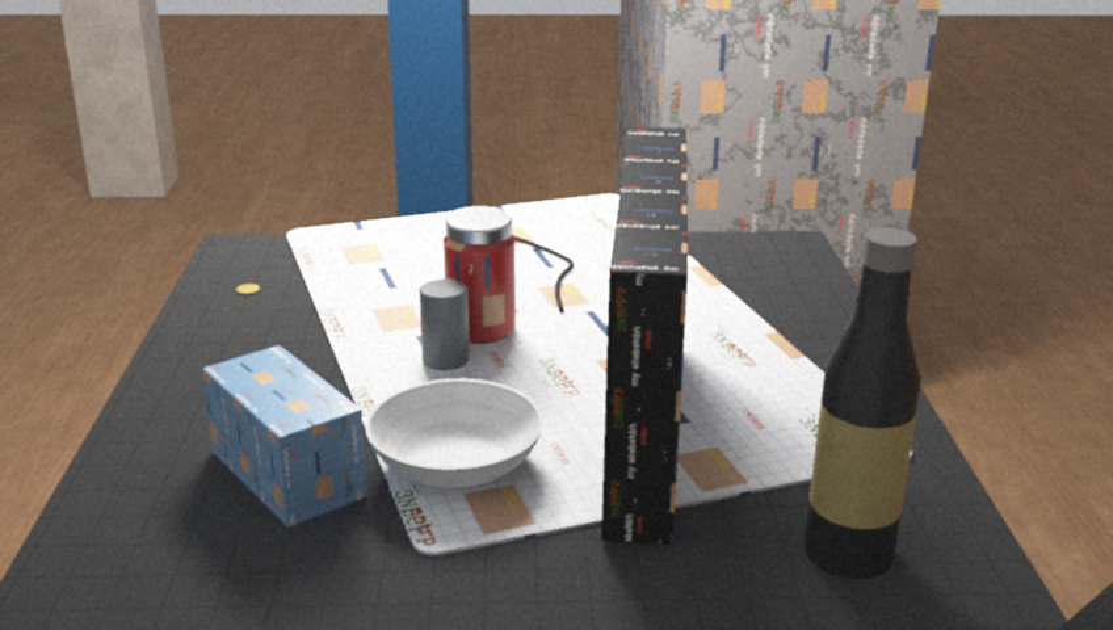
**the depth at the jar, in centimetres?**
107.8

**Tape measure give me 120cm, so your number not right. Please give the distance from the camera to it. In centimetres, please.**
120

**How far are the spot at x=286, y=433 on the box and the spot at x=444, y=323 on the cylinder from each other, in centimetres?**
26.8

